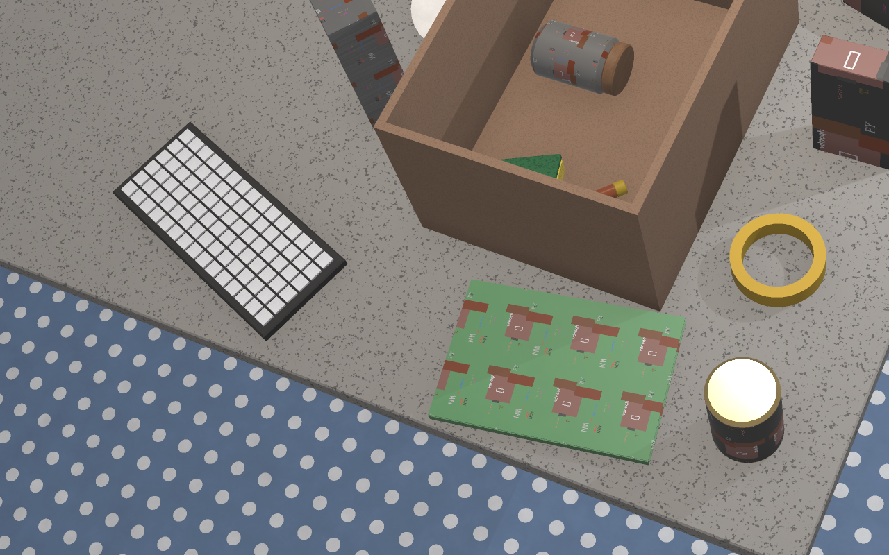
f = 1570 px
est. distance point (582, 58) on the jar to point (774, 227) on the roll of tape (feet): 1
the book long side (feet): 0.8
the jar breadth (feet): 0.2
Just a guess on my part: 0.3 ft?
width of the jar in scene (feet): 0.2
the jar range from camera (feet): 5.9
